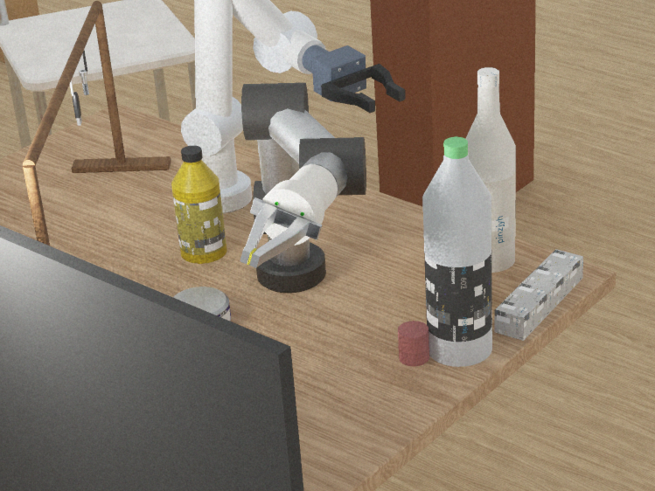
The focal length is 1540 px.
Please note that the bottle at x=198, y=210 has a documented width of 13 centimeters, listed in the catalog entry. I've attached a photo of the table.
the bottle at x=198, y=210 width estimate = 13 centimeters
